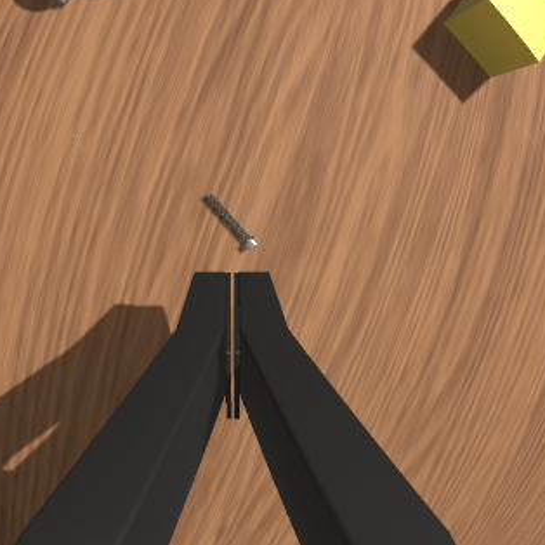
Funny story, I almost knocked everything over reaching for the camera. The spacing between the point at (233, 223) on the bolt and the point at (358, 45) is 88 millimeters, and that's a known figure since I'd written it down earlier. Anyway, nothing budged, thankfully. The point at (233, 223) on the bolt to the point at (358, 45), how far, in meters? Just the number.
0.088
